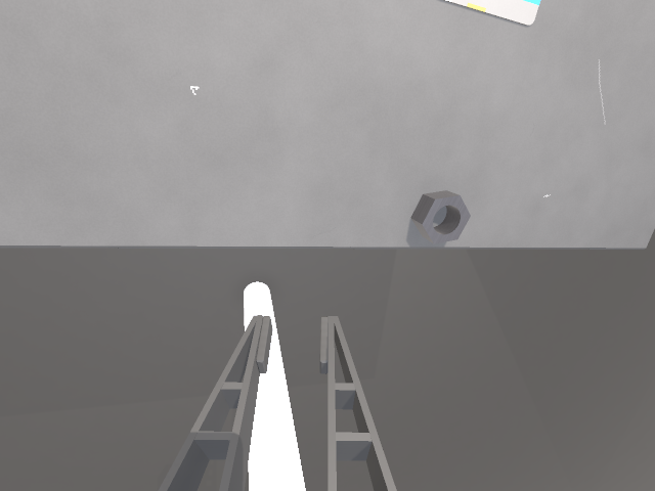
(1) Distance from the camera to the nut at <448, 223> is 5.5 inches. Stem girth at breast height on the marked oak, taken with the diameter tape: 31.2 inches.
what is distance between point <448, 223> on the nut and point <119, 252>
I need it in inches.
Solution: 30.1
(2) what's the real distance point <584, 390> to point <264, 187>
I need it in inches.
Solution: 66
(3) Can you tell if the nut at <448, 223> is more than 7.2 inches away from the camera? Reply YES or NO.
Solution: NO
